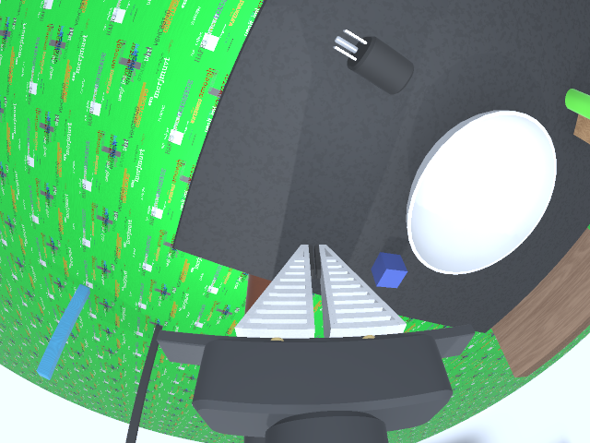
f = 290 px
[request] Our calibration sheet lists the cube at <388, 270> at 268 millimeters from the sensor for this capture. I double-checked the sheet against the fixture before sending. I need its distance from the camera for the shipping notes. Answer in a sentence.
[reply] The camera sees the cube at <388, 270> at a depth of 268 millimeters.
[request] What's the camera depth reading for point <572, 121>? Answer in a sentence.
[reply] Measured from the camera, point <572, 121> is 198 millimeters away.
